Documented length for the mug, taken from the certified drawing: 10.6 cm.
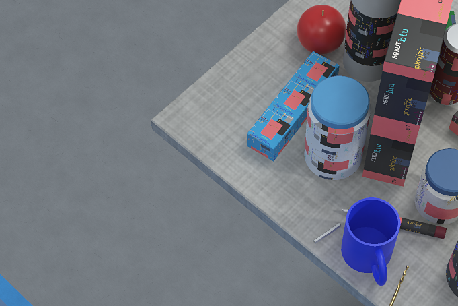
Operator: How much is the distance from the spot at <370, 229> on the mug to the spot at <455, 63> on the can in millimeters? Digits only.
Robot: 260
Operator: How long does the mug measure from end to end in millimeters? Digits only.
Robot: 106
